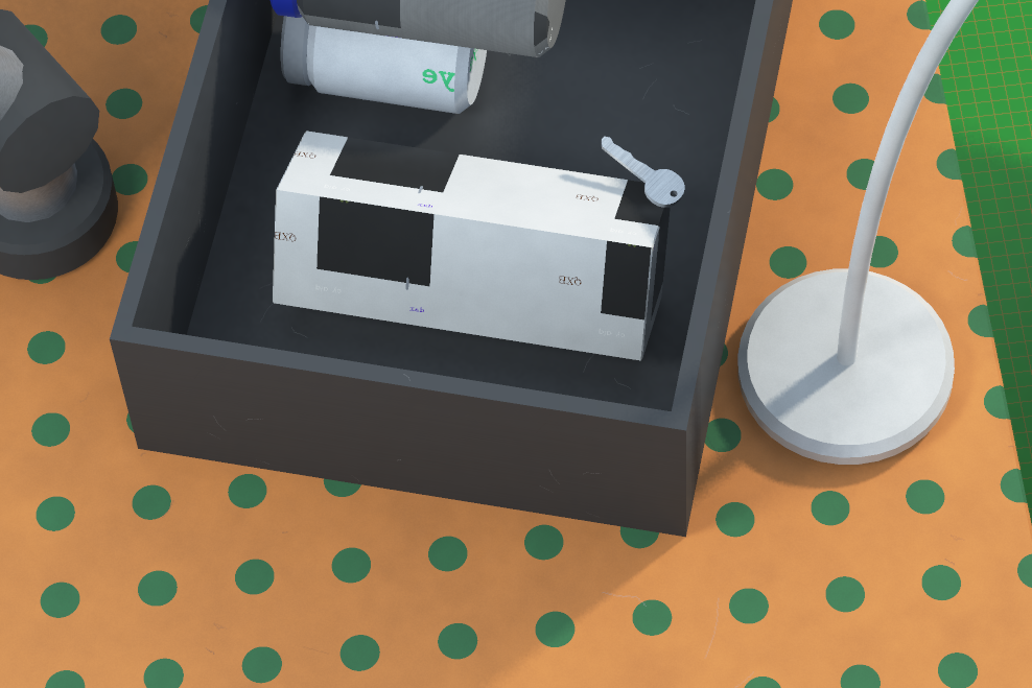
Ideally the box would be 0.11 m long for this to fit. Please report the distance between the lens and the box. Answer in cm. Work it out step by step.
True span: about 20.9 cm
Opposite edges: (275, 215), (662, 274)
Span in pixels = sqrt((662 - 275)^2 + (274 - 215)^2) = 391 px
Focal length: about 3790 px
Depth = focal length * true span / span in pixels = 3790 * 20.9 / 391 = 202.6 cm
